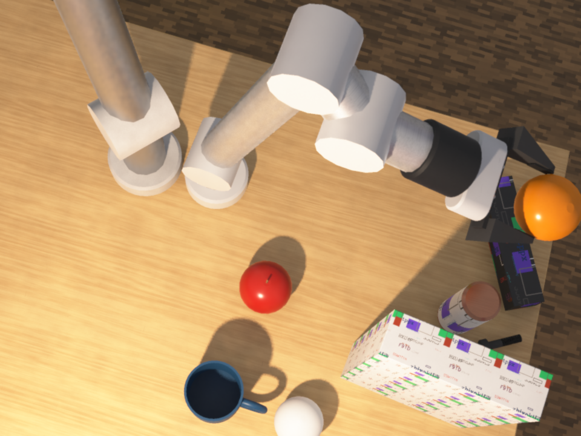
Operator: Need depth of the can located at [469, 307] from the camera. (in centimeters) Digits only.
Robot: 105.8
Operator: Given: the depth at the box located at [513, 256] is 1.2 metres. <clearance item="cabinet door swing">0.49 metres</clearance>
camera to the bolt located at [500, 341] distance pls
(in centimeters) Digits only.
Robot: 118.7
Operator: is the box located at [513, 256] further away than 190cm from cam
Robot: No
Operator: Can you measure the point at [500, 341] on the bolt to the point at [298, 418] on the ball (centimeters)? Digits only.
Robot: 32.4
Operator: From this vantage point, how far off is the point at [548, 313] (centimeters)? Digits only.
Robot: 216.4
